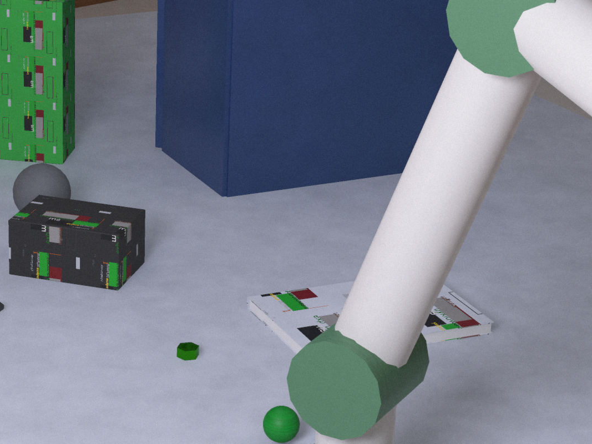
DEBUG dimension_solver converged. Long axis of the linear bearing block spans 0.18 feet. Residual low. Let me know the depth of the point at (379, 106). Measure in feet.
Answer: 7.3 feet, roughly.
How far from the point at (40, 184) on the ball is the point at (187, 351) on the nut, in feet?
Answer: About 1.3 feet, straight-line.
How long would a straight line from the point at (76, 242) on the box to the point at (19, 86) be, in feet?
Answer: Roughly 1.3 feet.
